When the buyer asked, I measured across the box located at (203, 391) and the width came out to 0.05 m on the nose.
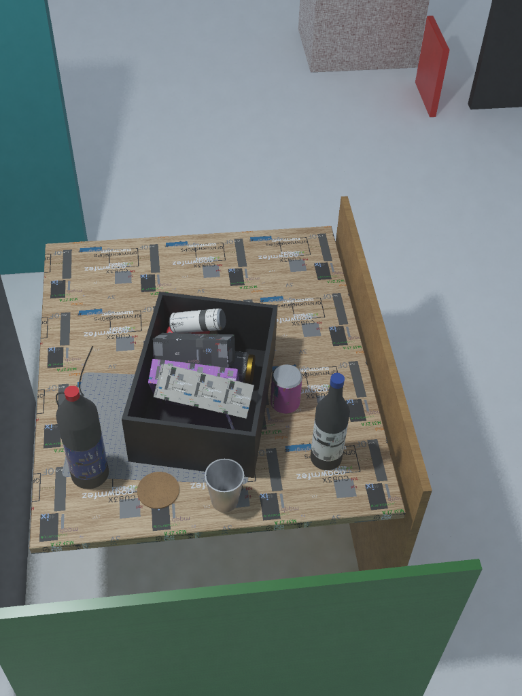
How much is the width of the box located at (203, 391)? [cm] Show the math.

Actual size = 5.0 cm (from the question)
So the width is 5.0 cm.
